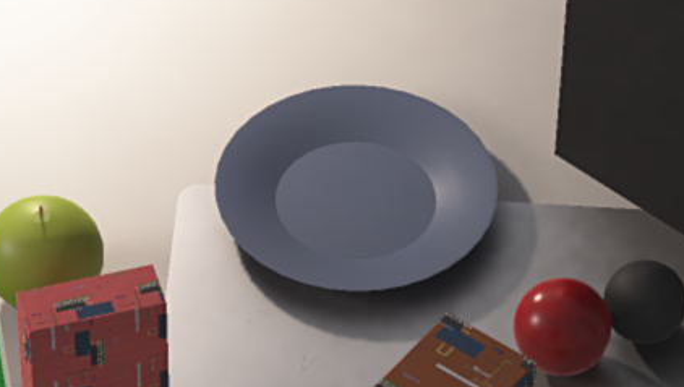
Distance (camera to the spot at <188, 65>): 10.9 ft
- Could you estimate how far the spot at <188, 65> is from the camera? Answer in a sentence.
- That's given as 10.9 ft.
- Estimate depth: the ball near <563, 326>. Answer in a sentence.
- It's 10 ft away.
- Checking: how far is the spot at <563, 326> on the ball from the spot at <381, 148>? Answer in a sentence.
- I get 0.9 ft.
